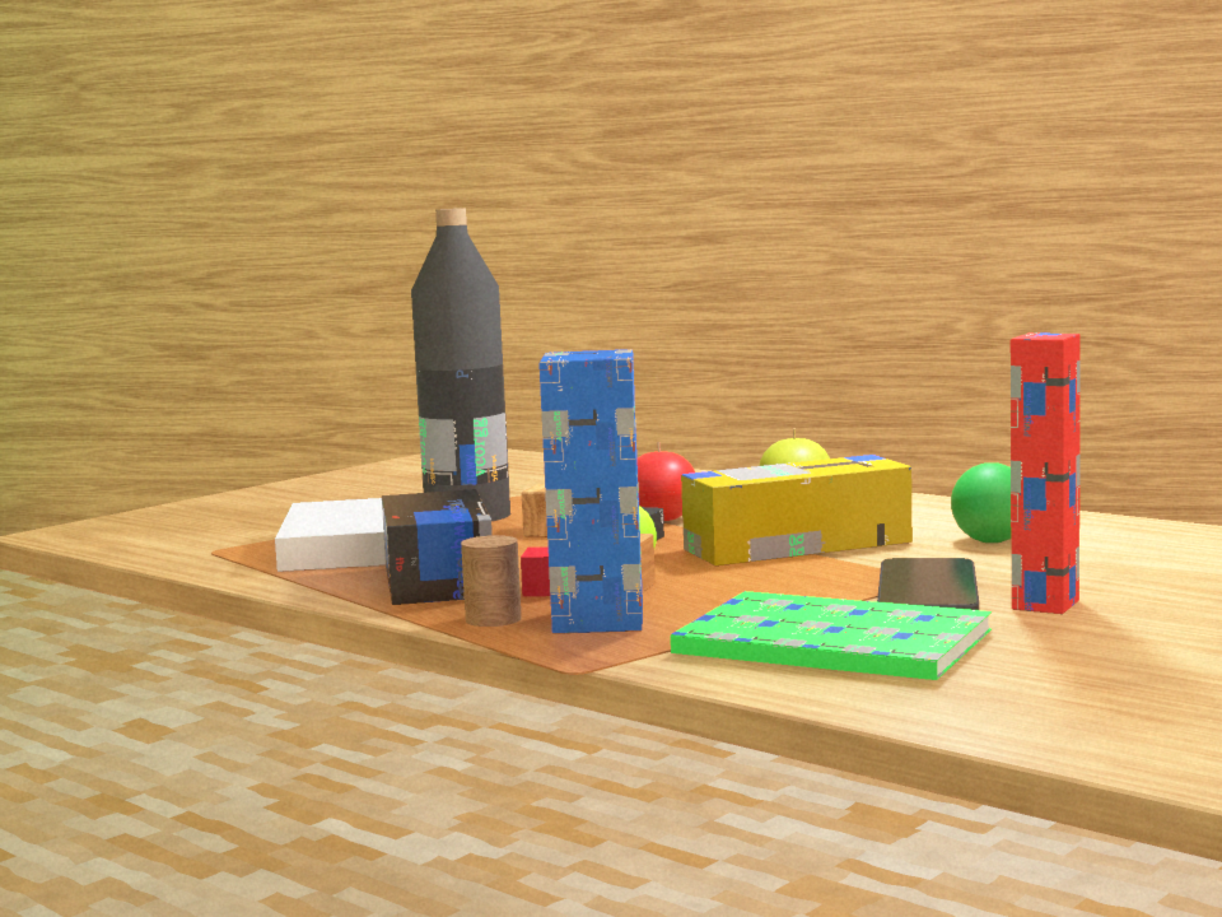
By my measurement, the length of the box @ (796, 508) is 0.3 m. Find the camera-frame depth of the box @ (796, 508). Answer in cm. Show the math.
Real span = 30.0 cm (from the question)
Opposite edges: (682, 521), (910, 498)
Span in the image = √((910 − 682)² + (521 − 498)²) = 229 px
Focal length ≈ 1740 px
Depth = focal length × real span / span in the image = 1740 × 30.0 / 229 = 227.9 cm
